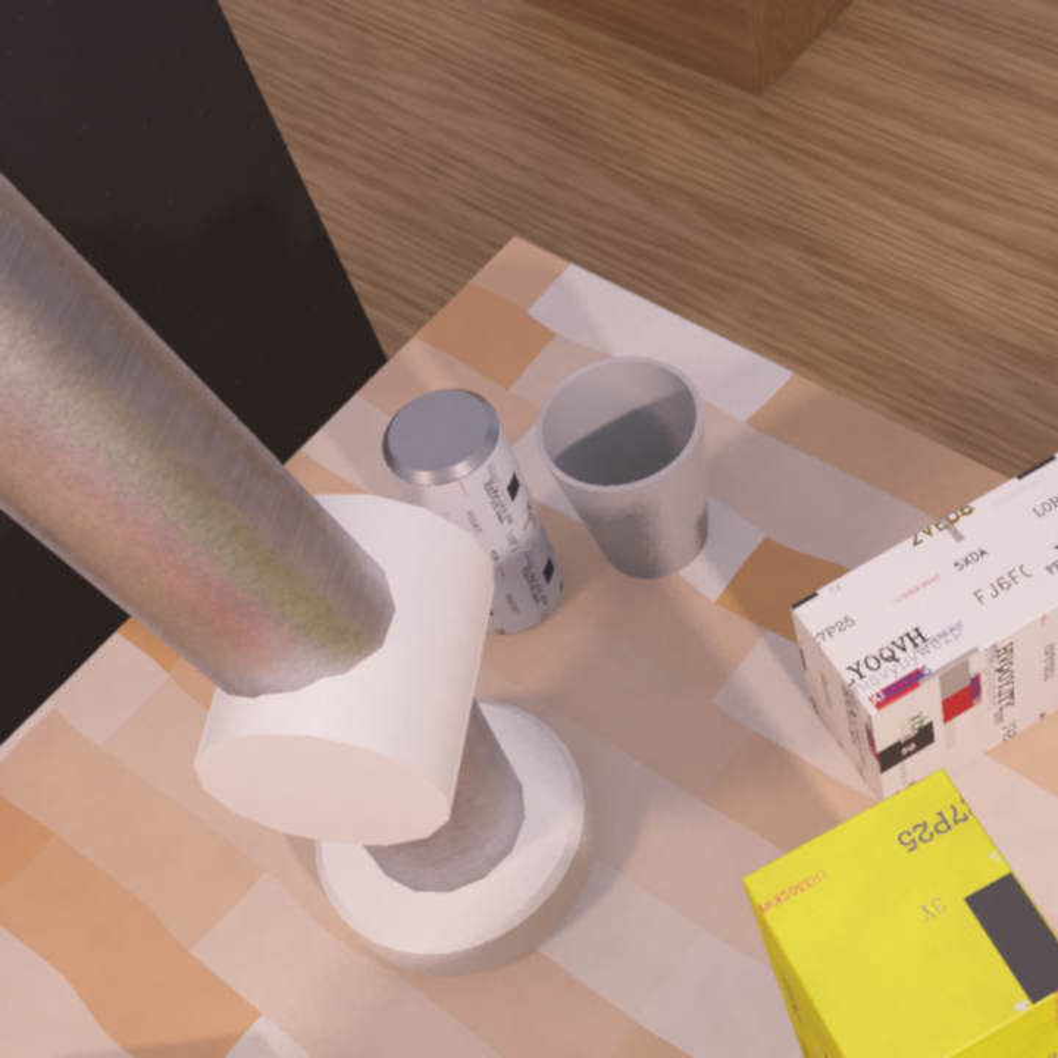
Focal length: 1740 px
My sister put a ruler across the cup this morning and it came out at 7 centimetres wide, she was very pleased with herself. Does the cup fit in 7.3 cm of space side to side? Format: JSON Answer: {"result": true}
